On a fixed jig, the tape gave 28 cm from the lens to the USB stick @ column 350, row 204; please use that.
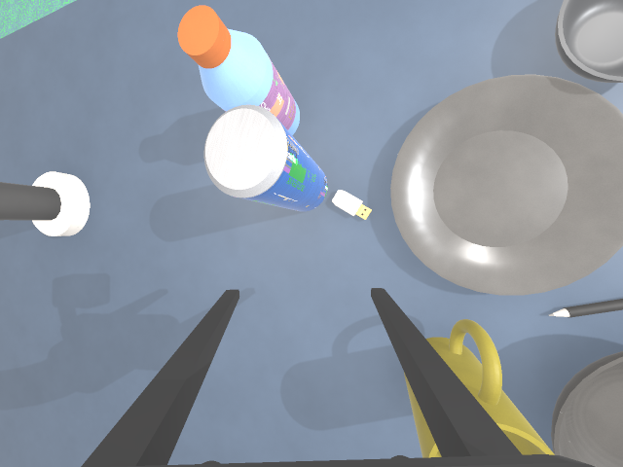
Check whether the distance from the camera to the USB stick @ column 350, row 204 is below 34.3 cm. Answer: yes
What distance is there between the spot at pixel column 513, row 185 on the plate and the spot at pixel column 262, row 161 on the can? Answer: Straight line: 25.4 cm.
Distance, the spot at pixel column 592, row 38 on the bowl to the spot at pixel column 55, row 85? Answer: 71.4 cm
